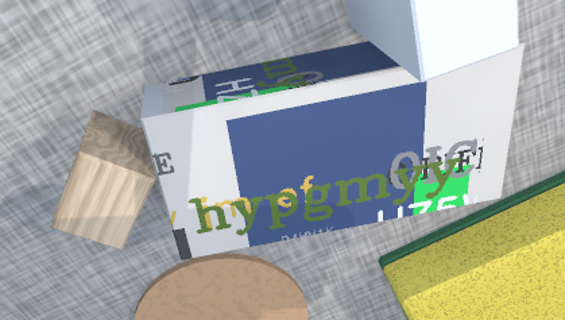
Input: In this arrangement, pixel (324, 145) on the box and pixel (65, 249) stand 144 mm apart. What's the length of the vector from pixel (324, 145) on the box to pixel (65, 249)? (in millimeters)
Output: 144 mm
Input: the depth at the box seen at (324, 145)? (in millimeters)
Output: 201 mm
